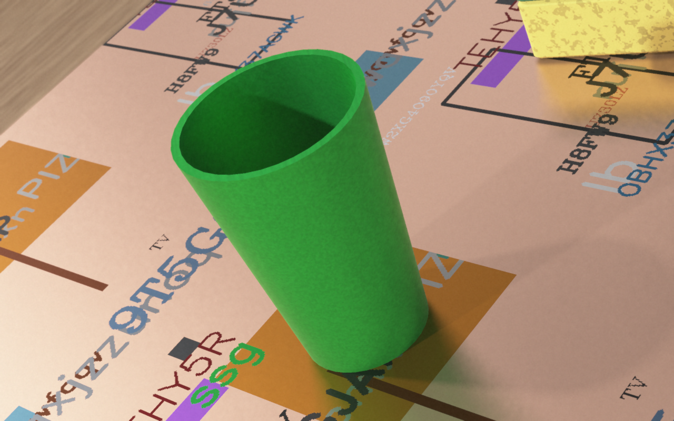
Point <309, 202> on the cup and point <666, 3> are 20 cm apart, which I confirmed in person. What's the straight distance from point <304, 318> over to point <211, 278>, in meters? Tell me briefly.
A straight line from point <304, 318> to point <211, 278> would be 0.097 m long.

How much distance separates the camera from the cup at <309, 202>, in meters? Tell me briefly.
The cup at <309, 202> has a depth from the camera of 0.455 m.

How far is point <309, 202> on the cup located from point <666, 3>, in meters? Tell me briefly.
As the crow flies, point <309, 202> on the cup to point <666, 3> is 0.2 m.

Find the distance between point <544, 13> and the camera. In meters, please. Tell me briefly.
In camera coordinates, point <544, 13> has a depth of 0.601 m.

